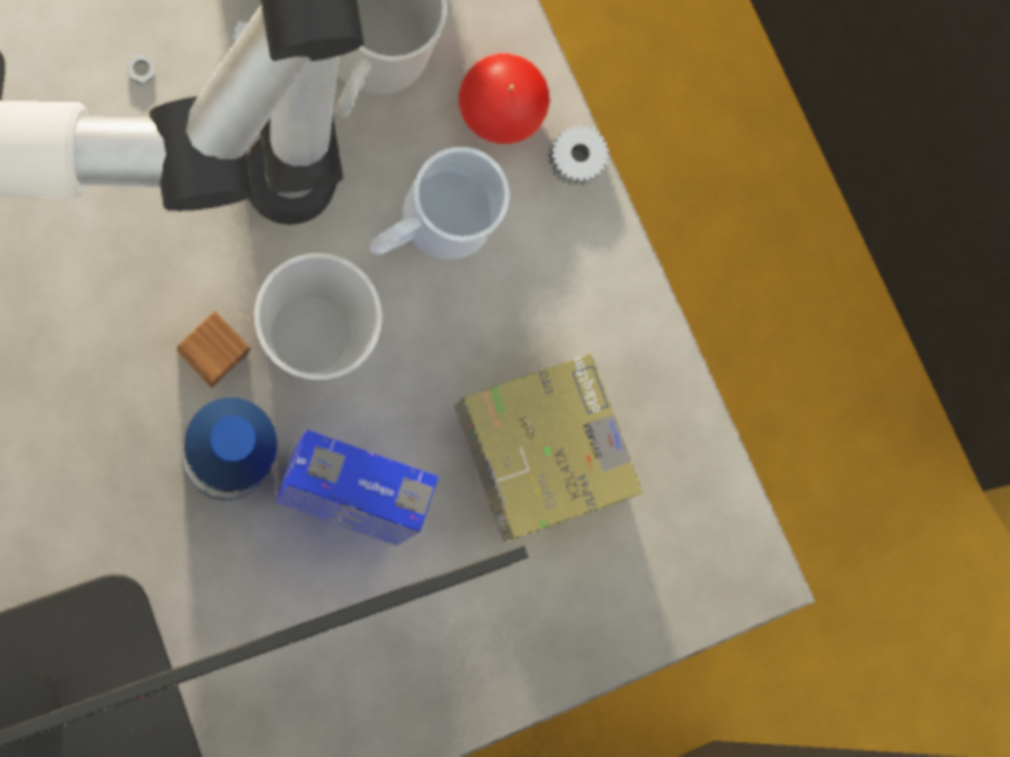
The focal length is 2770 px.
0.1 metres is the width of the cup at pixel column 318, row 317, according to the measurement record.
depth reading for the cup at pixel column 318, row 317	2.2 metres.
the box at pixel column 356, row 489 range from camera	2 metres.
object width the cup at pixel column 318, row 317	0.1 metres.
